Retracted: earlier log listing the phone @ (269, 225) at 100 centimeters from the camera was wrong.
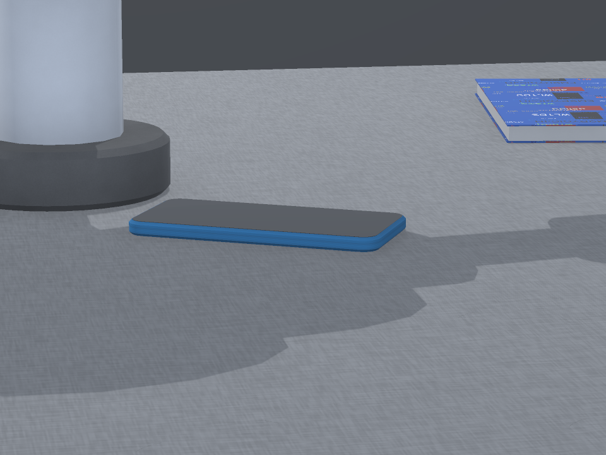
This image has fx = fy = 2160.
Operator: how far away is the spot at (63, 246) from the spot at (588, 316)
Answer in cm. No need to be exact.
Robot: 30 centimeters
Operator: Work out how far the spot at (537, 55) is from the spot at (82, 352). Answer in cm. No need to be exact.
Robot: 115 centimeters
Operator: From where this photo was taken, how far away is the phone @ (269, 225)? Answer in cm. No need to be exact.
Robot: 119 centimeters
